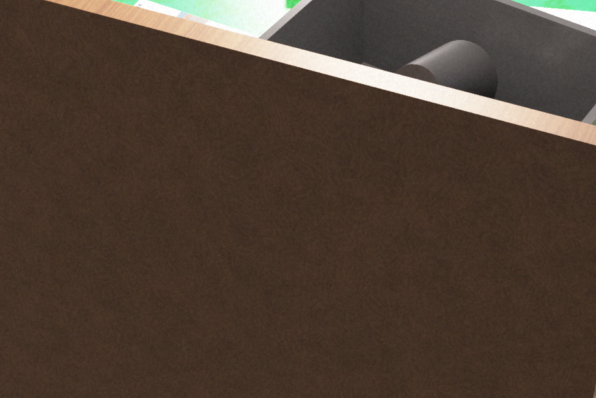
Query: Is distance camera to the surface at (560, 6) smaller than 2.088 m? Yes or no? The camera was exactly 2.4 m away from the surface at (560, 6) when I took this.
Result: No
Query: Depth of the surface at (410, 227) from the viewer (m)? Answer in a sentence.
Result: The depth is 1.376 m.
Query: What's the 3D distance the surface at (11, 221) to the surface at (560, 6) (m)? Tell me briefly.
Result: 1.143 m
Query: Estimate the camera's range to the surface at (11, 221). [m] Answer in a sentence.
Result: That's 1.658 m.
